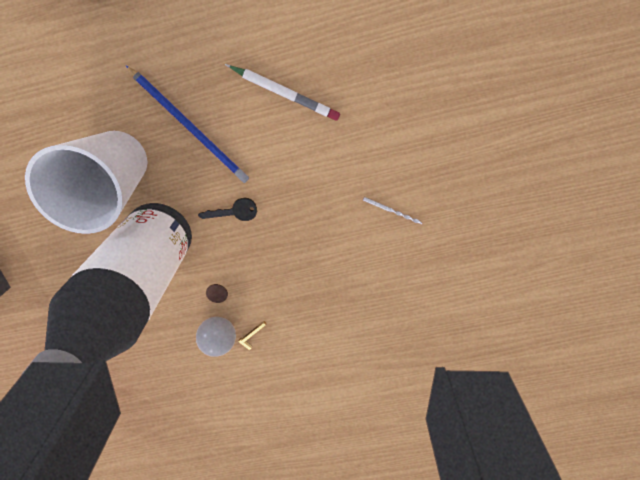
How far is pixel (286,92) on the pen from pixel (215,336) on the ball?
23.8 cm
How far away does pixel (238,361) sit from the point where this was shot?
49.1 cm
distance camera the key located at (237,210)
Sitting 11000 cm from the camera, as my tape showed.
It looks closer to 40.2 cm, so I'd double-check that 11000 cm.
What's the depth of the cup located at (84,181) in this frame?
36.3 cm
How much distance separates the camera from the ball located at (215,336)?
43 cm
